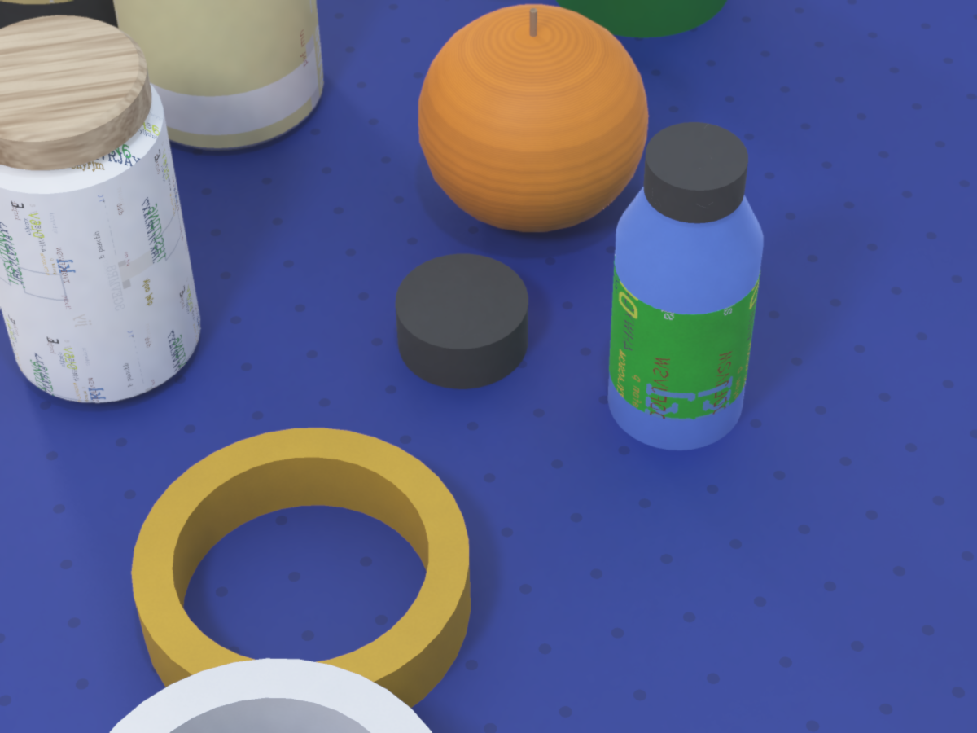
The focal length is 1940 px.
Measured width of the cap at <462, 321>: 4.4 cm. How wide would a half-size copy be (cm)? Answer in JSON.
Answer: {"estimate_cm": 2.2}
